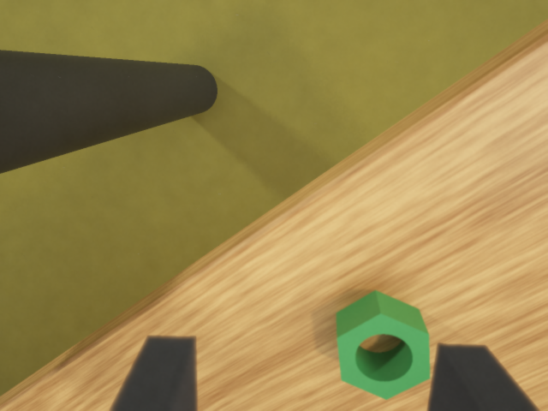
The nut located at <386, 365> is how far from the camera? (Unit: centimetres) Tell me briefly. I'd say 19.3 centimetres.
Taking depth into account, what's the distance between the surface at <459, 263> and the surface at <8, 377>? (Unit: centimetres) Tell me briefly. That's roughly 124.3 centimetres.
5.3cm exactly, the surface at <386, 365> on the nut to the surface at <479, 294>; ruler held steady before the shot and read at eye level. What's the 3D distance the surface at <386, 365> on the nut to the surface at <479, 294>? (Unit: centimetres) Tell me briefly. You said it's 5.3 centimetres.
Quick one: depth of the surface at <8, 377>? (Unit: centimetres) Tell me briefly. It's 106.2 centimetres away.
